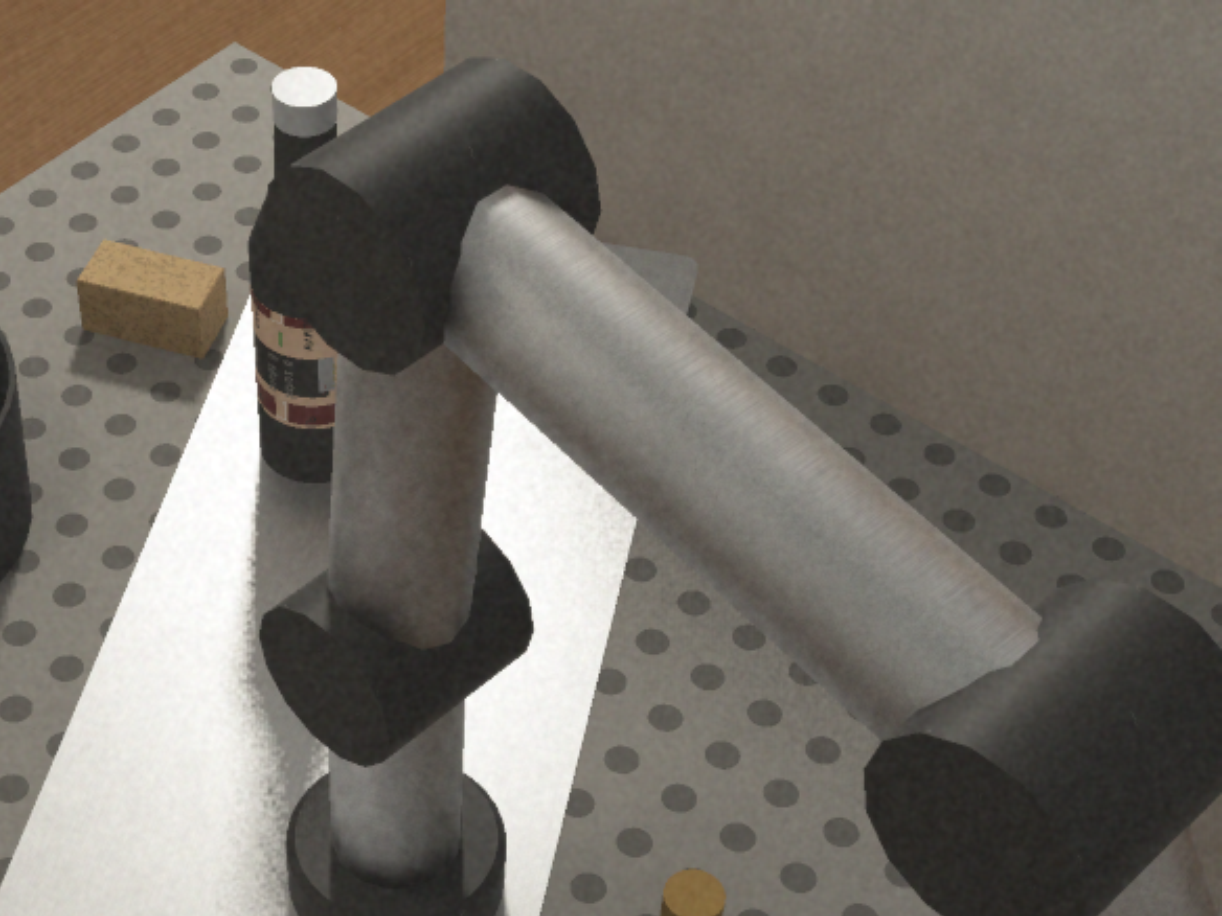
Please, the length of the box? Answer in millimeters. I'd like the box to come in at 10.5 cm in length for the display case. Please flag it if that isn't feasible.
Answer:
About 83 millimeters, I think.
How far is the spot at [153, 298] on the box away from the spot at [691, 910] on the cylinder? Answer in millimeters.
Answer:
My estimate is 468 millimeters.
